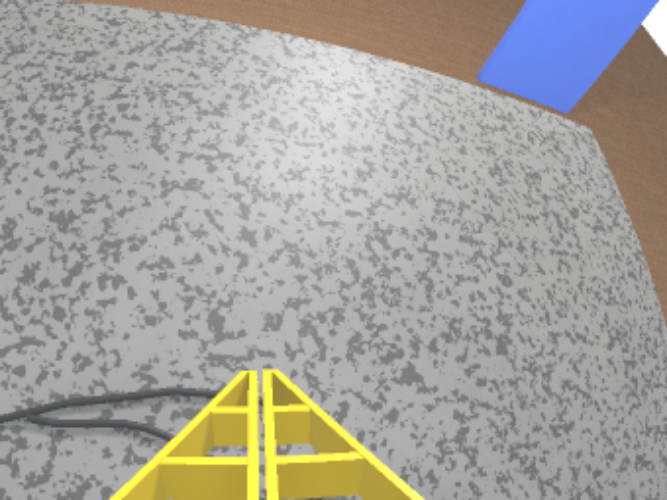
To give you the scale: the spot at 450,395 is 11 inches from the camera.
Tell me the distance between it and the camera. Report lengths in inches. 11 inches.
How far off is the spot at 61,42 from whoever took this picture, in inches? About 12.3 inches.
